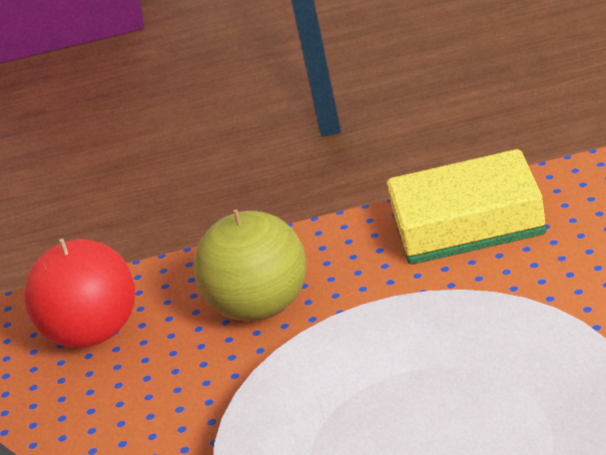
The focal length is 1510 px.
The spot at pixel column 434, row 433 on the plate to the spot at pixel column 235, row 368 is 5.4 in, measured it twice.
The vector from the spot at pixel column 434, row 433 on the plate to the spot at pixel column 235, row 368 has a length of 5.4 in.
